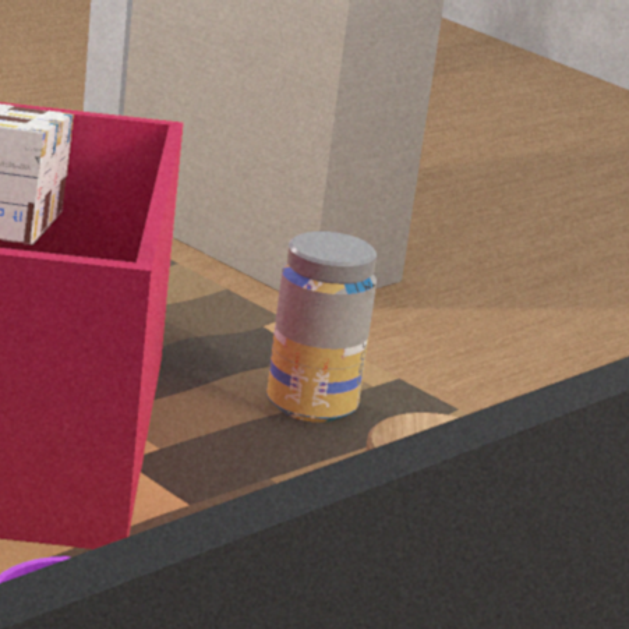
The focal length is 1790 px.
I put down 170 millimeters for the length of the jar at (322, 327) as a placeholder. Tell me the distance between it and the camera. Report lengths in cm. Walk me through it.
Real size ≈ 12.3 cm
Endpoints: (308, 421), (335, 233)
Apparent size = √((335 − 308)² + (421 − 233)²) = 190 px
Depth = focal length × real size / apparent size = 1790 × 12.3 / 190 = 115.9 cm
